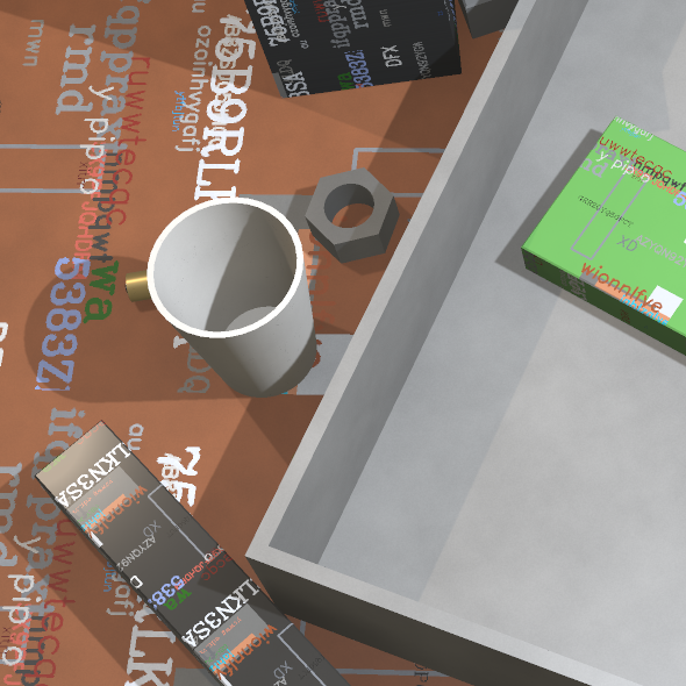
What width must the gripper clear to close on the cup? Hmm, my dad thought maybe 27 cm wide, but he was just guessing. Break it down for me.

Distance from the camera ≈ 110.1 cm
Edge pixels: (178, 217), (313, 362)
Apparent span = √((313 - 178)² + (362 - 217)²) = 198 px
Focal length ≈ 2360 px
Actual span = distance from the camera × apparent span / focal length = 110.1 × 198 / 2360 = 9.2 cm
